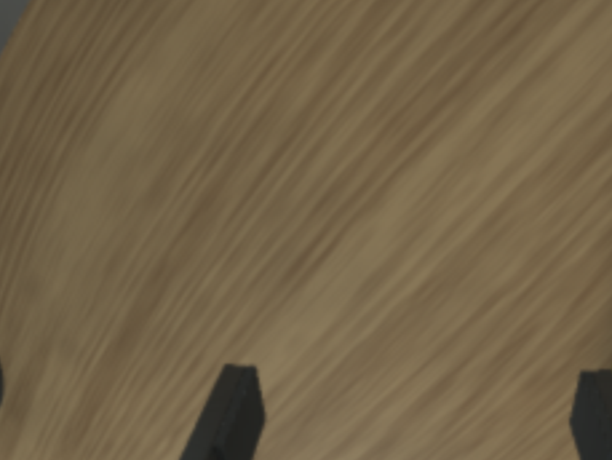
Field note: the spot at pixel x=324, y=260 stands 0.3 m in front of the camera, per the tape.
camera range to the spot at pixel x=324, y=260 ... 0.3 m
